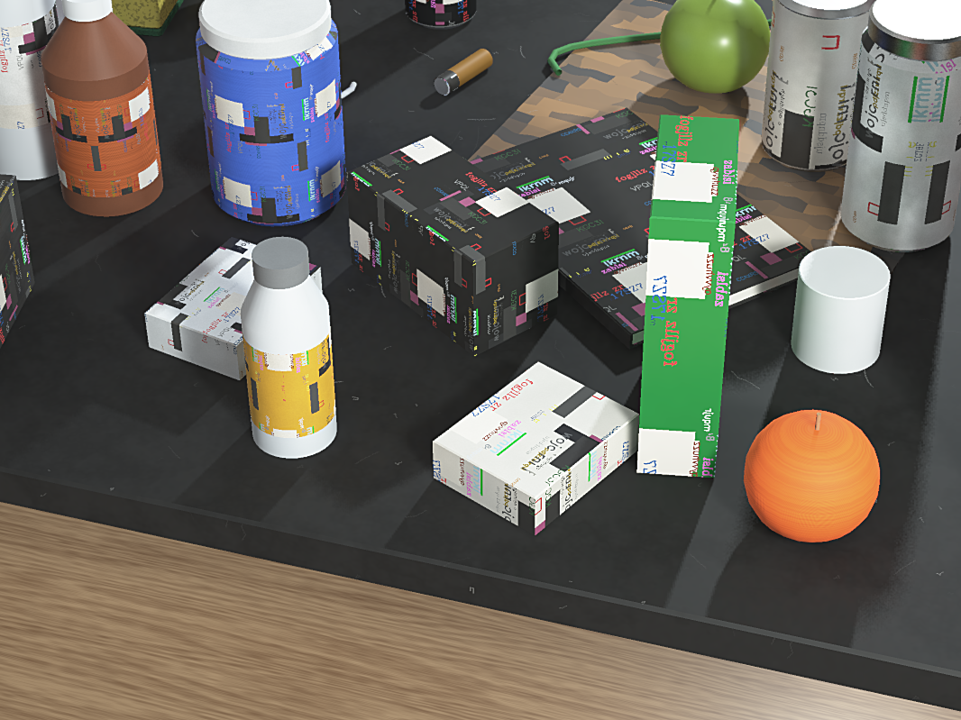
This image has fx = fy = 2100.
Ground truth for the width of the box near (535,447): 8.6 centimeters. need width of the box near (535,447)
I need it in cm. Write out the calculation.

True size = 8.6 cm (from the question)
There's nothing to calculate: the width is 8.6 cm.
